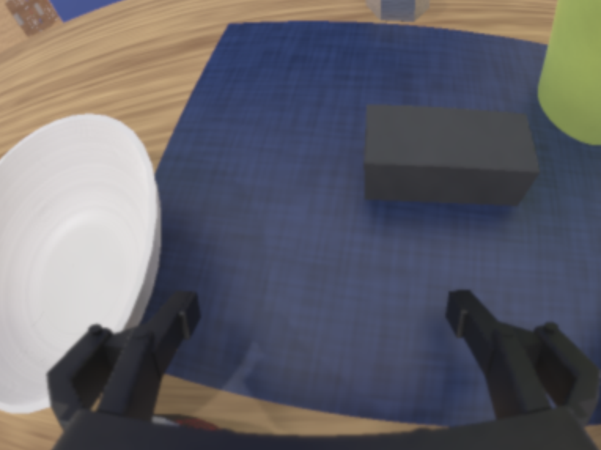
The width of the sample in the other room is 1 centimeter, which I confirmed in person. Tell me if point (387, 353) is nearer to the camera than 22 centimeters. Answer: yes
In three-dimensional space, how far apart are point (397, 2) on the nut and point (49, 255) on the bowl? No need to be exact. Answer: 25 centimeters
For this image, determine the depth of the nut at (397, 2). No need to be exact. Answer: 21 centimeters
